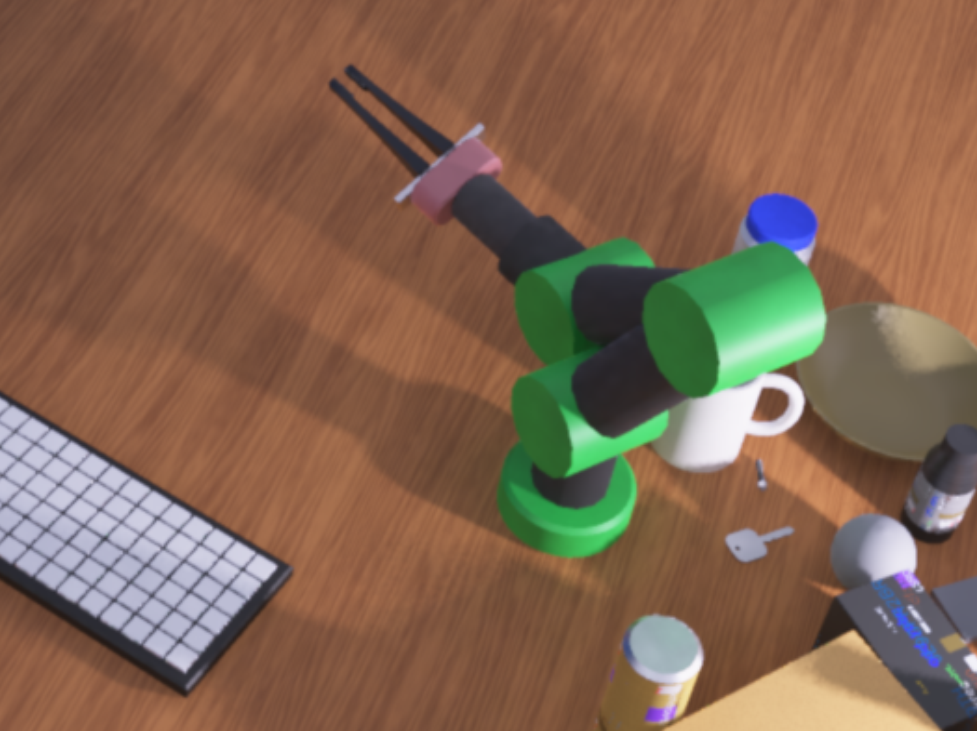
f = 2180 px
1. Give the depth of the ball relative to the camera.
about 1.6 m
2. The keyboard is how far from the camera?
about 1.58 m
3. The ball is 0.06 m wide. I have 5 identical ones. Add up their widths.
0.3 m
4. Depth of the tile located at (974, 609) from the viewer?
about 1.64 m
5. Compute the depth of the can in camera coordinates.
about 1.43 m
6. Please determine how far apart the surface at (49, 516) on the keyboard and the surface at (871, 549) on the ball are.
about 0.6 m
